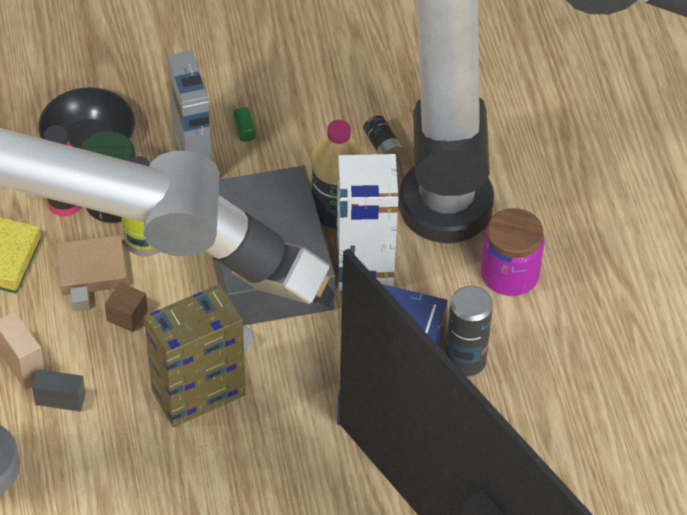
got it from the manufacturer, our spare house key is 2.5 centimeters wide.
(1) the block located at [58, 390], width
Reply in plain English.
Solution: Edge to edge, the block located at [58, 390] spans 7 centimeters.
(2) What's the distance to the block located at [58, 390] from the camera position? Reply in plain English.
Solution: The camera is separated from the block located at [58, 390] by 281 centimeters.
